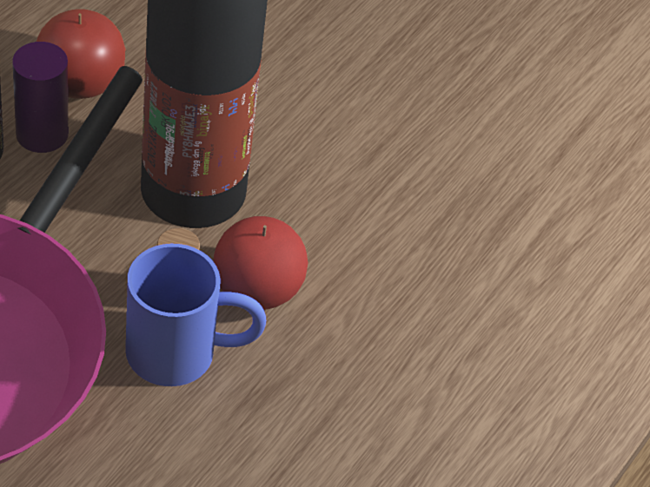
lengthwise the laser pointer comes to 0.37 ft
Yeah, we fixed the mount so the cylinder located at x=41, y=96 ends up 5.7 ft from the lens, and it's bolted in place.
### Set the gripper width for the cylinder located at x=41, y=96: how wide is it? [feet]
0.2 ft wide.

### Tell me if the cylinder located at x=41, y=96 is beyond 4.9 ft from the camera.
Yes.

